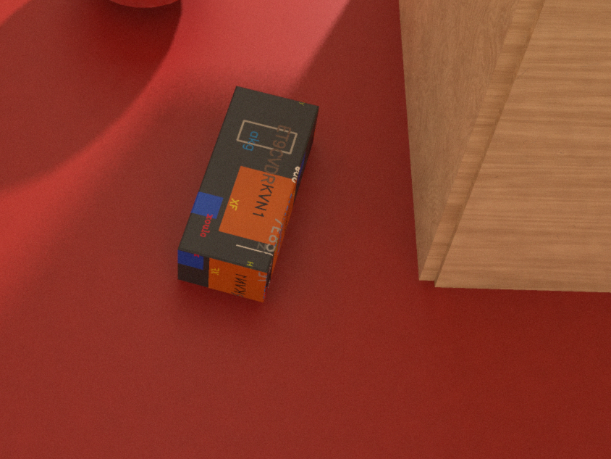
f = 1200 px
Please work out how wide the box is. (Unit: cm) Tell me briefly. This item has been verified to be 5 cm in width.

5 cm, as you mentioned.

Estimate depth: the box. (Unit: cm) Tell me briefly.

That's 63.2 cm.

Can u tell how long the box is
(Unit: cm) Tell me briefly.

11.5 cm.

